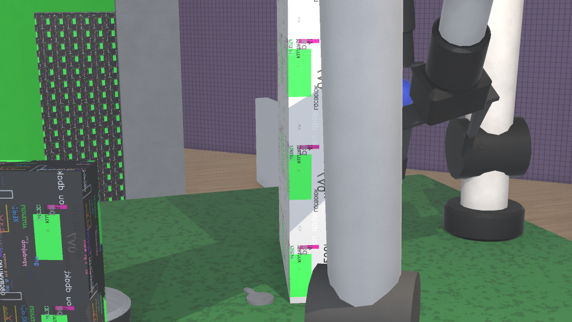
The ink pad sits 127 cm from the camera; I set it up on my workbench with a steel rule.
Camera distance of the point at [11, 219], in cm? 53 cm.
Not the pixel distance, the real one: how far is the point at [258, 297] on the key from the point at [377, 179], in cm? About 41 cm apart.
